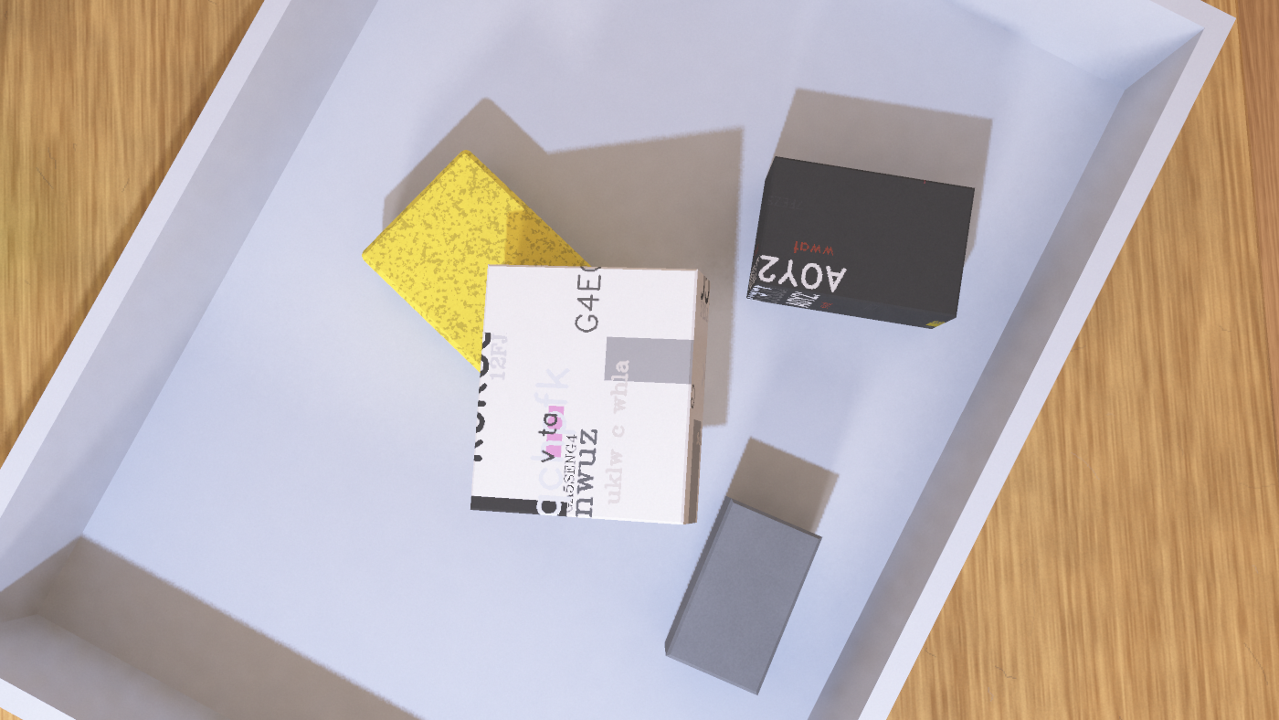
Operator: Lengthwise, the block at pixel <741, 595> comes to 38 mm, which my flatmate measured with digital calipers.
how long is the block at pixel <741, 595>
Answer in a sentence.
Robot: The overall length of the block at pixel <741, 595> works out to 38 mm.
